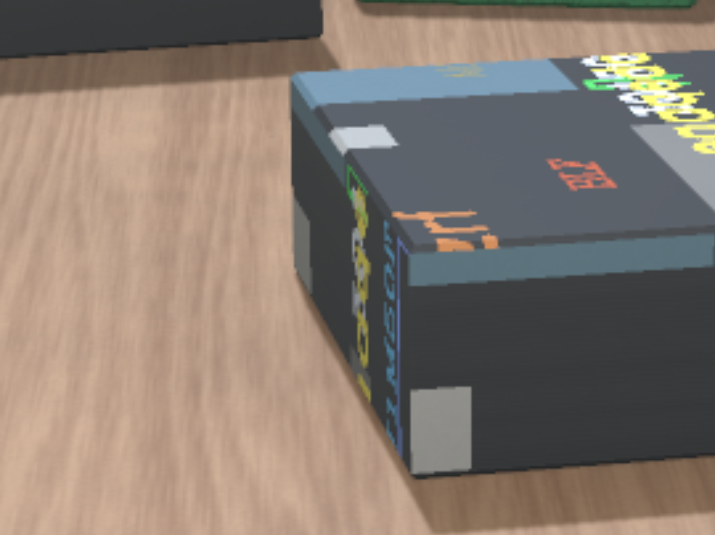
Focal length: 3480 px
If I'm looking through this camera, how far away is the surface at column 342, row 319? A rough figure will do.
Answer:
45 cm
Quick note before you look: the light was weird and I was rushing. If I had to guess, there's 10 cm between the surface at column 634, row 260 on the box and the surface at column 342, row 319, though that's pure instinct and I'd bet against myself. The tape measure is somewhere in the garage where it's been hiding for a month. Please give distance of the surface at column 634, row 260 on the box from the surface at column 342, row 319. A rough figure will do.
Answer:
6 cm
